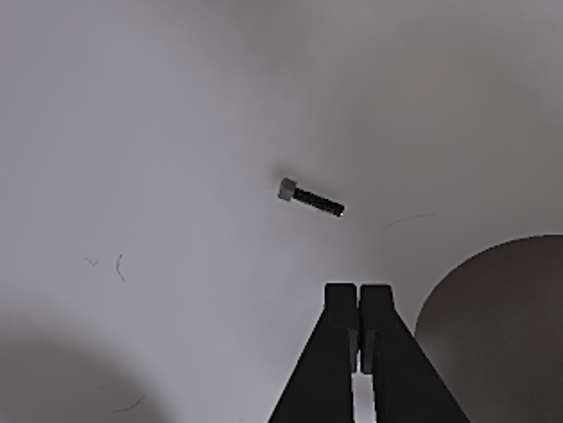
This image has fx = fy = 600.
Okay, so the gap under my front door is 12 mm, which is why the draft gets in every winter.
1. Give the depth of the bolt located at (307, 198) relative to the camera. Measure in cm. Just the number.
17.6
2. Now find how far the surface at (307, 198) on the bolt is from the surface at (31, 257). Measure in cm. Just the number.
9.5
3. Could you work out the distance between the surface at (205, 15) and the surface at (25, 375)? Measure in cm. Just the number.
15.4
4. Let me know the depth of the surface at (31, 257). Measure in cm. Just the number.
20.3
